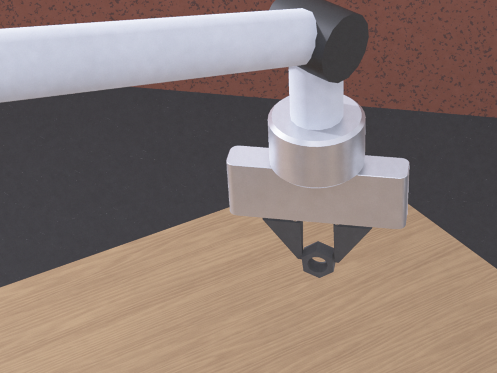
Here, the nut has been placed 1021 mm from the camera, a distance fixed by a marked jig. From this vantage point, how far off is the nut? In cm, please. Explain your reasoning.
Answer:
Depth = 102.1 cm, as given
So the depth is 102.1 cm.
